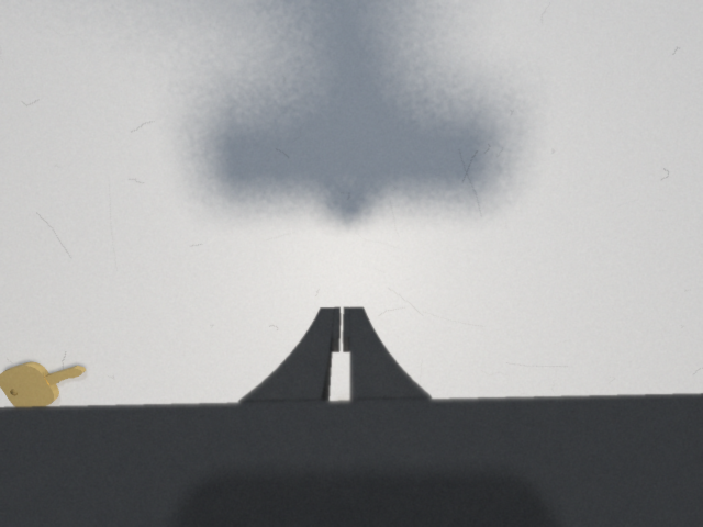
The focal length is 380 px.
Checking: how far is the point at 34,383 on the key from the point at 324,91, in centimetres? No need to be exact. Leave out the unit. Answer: 21
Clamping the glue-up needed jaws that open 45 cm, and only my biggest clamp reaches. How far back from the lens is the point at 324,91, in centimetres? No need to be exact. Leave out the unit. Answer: 16
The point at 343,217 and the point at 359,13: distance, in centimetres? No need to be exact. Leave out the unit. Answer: 8
